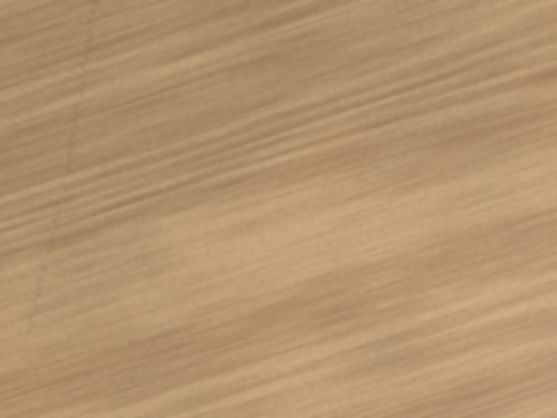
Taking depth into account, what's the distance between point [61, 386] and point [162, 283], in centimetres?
As the crow flies, point [61, 386] to point [162, 283] is 2cm.
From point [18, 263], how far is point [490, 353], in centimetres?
In the real scene, point [18, 263] and point [490, 353] are separated by 6.3cm, point to point.
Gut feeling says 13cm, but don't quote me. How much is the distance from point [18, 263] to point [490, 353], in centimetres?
Straight-line distance, point [18, 263] to point [490, 353]: 6.3cm.
